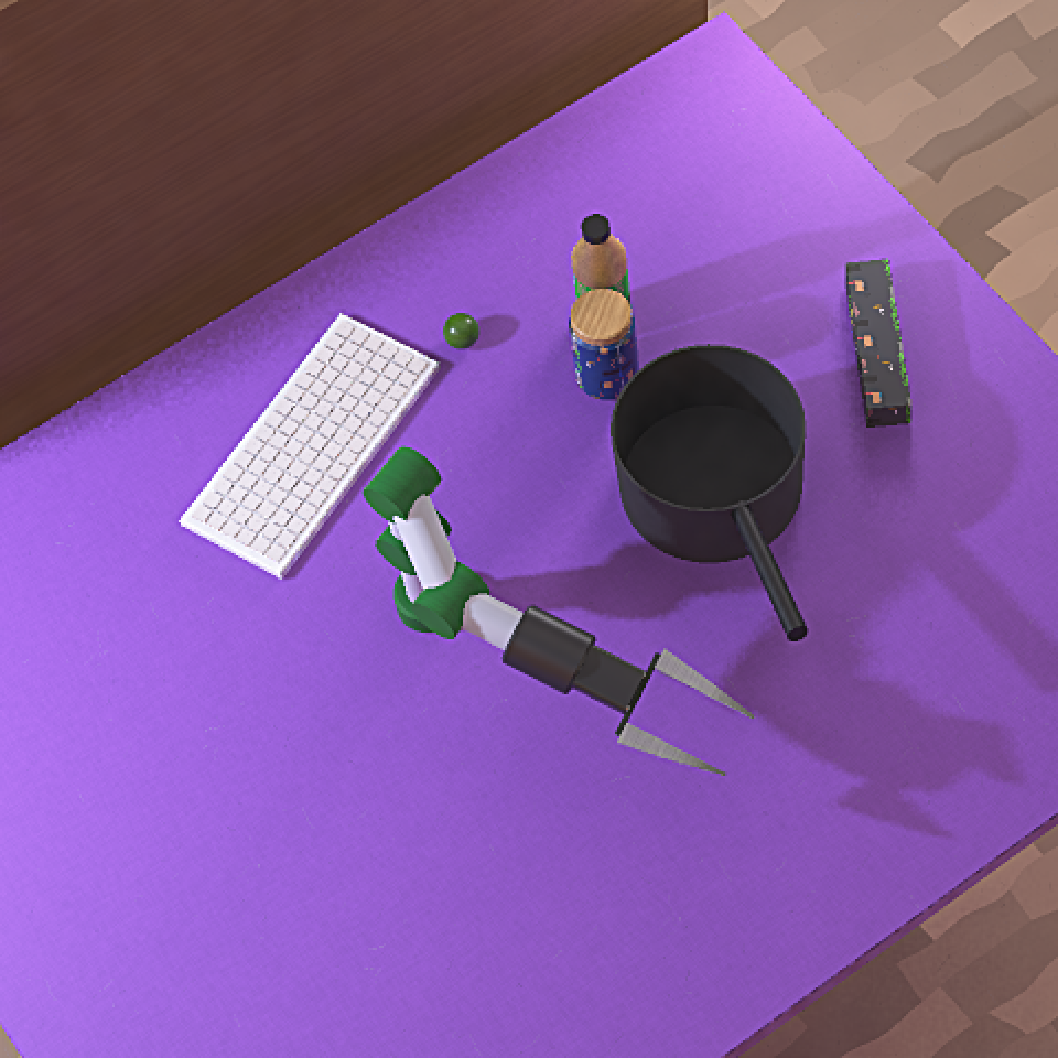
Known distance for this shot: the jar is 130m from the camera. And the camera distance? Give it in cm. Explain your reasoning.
130m can't be right, so I'll go by the picture.
Actual size ≈ 6.7 cm
Edges: (571, 348), (635, 340)
Size in the image = √((635 - 571)² + (348 - 340)²) = 64 px
Focal length ≈ 2870 px
Depth = focal length · actual size / size in the image = 2870 · 6.7 / 64 = 300.5 cm
